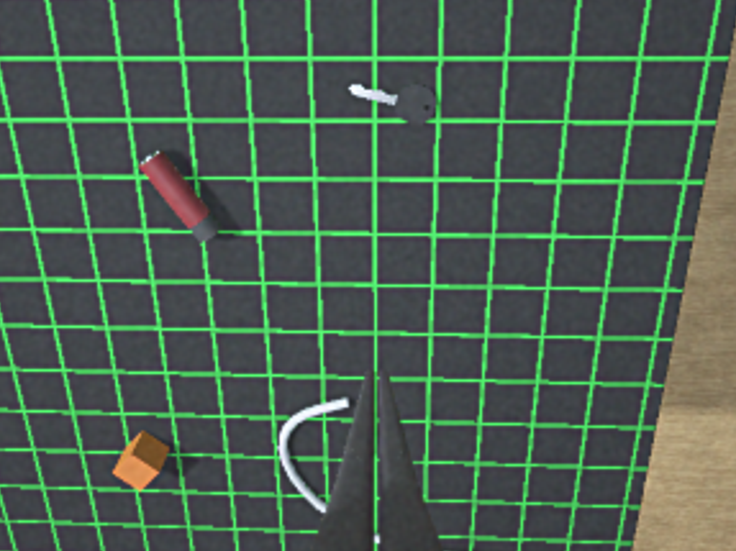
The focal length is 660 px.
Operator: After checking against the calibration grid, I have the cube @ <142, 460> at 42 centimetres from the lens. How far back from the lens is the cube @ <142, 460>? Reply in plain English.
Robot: 42 centimetres.
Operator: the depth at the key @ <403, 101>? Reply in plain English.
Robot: 32 centimetres from the camera.
